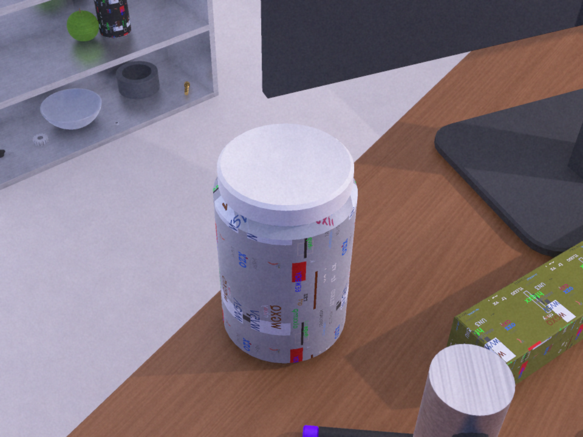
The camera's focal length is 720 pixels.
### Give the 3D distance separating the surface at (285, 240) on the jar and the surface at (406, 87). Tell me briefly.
Close to 1637 millimeters.

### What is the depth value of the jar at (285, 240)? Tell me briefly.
That's 381 millimeters.

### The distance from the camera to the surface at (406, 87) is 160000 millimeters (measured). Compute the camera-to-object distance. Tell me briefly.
Roughly 1947 millimeters. The 160000 millimeters figure must have the wrong number or unit.

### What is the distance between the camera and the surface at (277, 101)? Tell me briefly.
Depth: 1892 millimeters.

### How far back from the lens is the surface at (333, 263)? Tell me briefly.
409 millimeters or so.

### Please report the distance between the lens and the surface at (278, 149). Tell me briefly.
I'd estimate 406 millimeters.

